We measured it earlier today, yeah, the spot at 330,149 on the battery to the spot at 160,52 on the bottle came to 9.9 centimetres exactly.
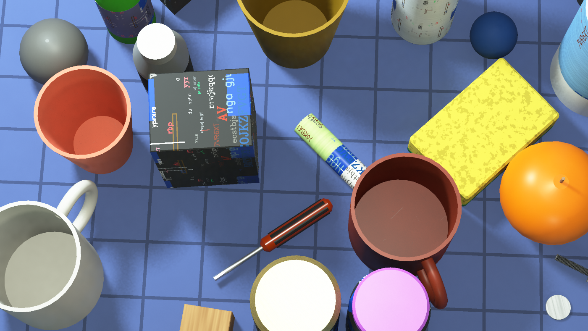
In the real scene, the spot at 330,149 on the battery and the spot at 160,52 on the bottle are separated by 9.9 centimetres, point to point.
